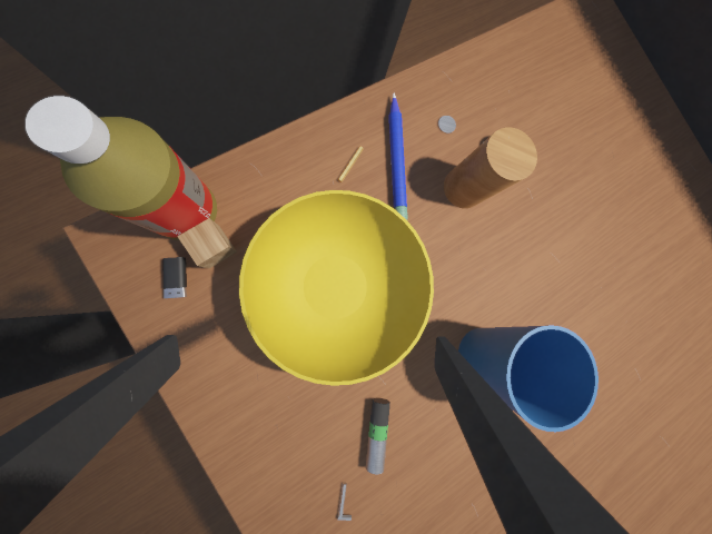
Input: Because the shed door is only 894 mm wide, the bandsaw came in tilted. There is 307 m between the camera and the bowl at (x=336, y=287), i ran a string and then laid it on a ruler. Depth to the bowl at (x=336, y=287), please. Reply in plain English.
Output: About 307 mm, going by the photo. Is 307 m a typo?
